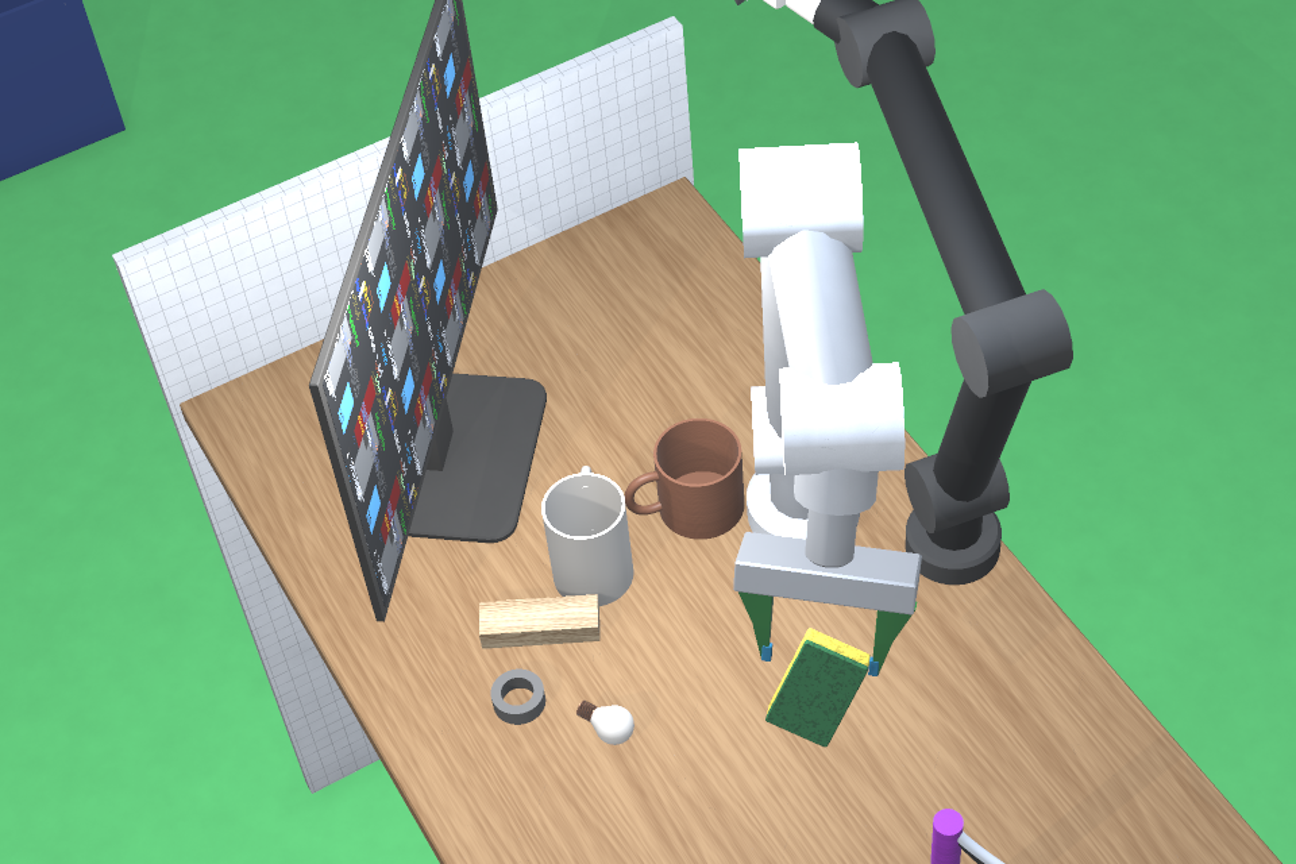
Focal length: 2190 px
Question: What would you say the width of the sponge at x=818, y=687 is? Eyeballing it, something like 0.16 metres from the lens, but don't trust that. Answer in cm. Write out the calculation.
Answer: Distance from the camera ≈ 186.2 cm
Edge pixels: (786, 671), (849, 704)
Apparent span = √((849 - 786)² + (704 - 671)²) = 71 px
Actual span = distance from the camera × apparent span / focal length = 186.2 × 71 / 2190 = 6.0 cm
